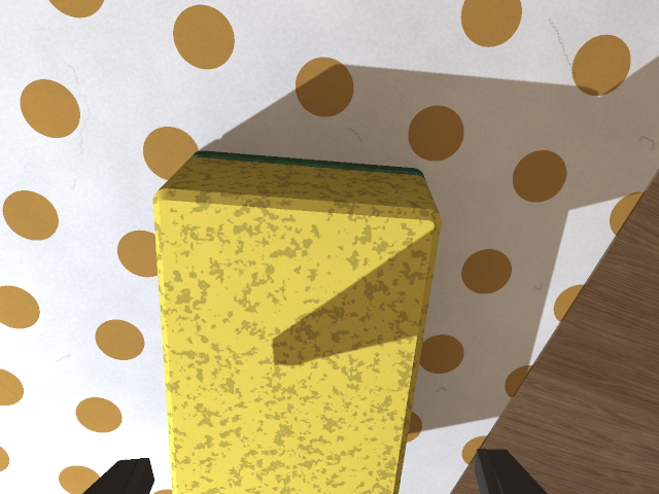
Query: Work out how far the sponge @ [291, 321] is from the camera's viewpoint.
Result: 13.7 centimetres
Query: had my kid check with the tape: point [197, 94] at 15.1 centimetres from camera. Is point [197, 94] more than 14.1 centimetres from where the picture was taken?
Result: yes
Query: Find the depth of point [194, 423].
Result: 15.1 centimetres
